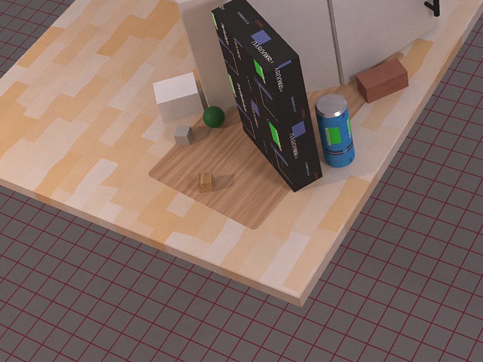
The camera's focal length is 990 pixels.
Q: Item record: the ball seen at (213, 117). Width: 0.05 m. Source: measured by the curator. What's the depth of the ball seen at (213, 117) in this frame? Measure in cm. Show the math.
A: True size ≈ 5.0 cm (from the question)
Edge pixels: (206, 109), (221, 124)
Apparent size = √((221 - 206)² + (124 - 109)²) = 21 px
Distance = focal length · true size / apparent size = 990 · 5.0 / 21 = 235.7 cm
